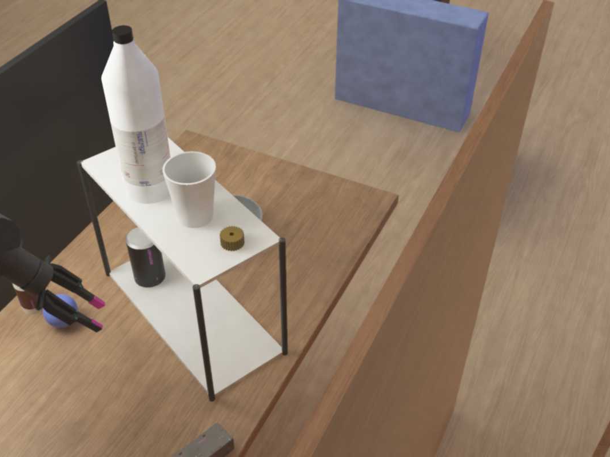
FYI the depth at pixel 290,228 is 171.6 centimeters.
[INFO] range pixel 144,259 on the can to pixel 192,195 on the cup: 35.1 centimeters
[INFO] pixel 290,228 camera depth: 171.6 centimeters
